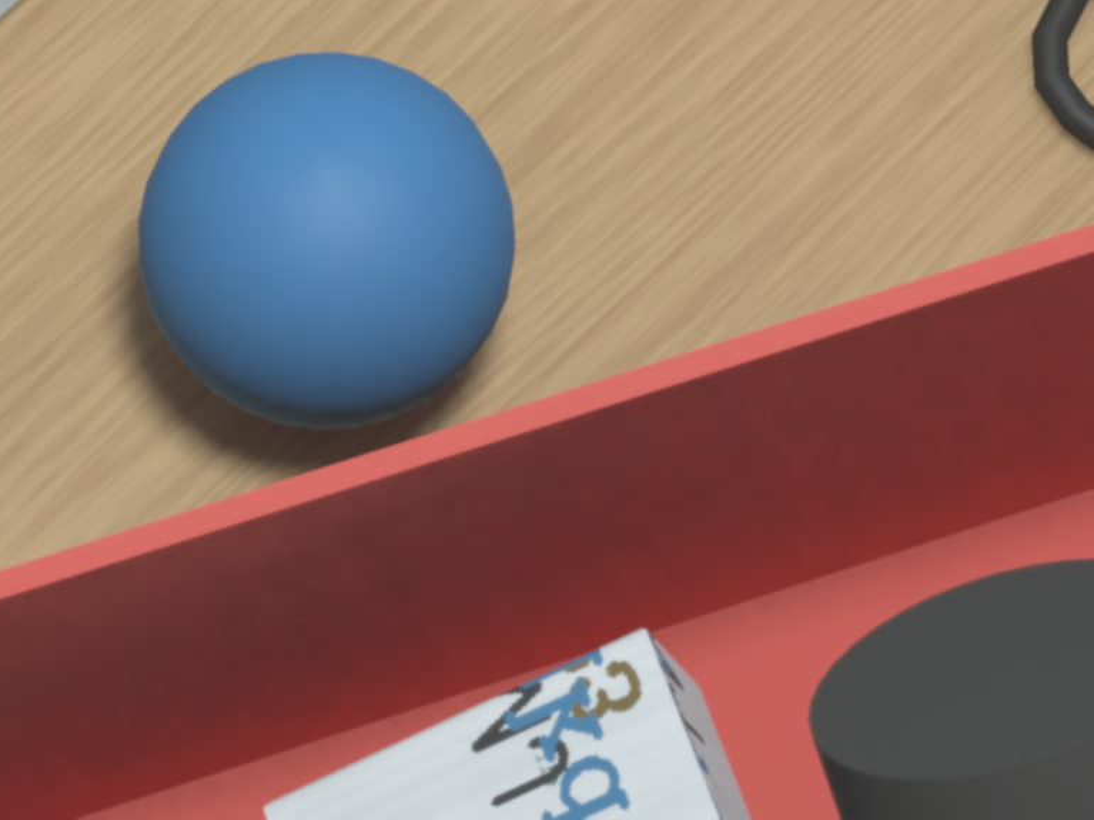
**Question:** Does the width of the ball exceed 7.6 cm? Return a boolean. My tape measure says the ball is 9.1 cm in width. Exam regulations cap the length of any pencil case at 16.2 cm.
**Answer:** True

